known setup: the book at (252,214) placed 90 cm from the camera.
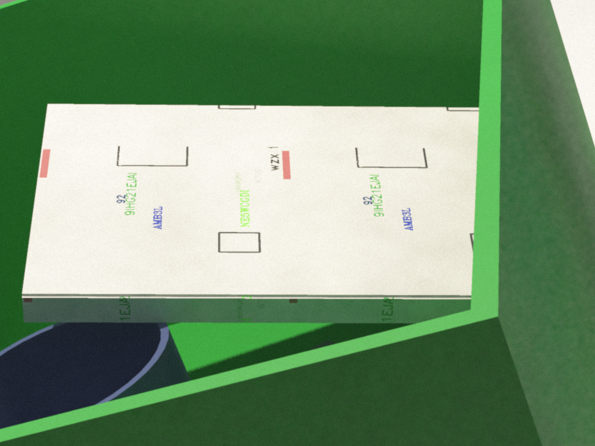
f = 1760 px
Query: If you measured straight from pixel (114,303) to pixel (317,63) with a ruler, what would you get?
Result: 24.6 cm
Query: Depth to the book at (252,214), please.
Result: 90 cm
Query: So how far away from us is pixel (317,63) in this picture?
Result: 103 cm
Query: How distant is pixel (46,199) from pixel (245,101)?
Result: 18.2 cm
